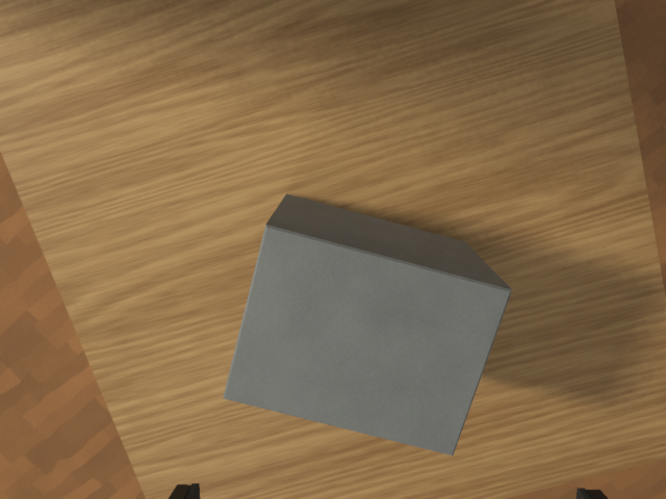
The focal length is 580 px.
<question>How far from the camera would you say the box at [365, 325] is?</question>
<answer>Estimated at 0.212 metres.</answer>
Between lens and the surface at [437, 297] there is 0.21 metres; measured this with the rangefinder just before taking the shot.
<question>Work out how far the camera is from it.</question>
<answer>0.21 metres from the camera.</answer>
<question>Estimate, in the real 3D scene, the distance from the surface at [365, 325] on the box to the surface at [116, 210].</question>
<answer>0.151 metres</answer>
